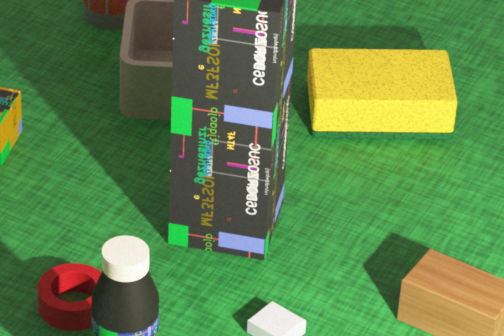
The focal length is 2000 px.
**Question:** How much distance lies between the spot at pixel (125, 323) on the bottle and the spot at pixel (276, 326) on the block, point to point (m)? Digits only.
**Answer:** 0.15

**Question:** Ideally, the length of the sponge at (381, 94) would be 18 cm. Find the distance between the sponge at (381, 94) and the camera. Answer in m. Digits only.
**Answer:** 1.55

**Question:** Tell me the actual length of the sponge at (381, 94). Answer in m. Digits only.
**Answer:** 0.11

